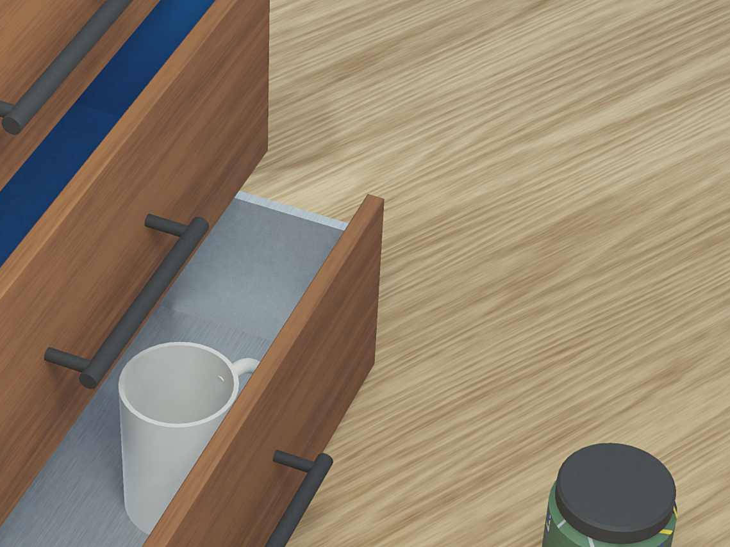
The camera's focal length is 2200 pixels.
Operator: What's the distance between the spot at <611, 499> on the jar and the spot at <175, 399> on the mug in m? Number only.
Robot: 0.307
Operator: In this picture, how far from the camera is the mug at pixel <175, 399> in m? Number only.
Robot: 1.44
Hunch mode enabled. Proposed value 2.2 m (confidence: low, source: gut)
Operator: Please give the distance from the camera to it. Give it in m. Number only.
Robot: 1.44
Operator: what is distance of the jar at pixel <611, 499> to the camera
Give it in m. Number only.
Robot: 1.305
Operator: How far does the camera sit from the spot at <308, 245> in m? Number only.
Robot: 1.493
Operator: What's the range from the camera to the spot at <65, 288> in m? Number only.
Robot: 1.204
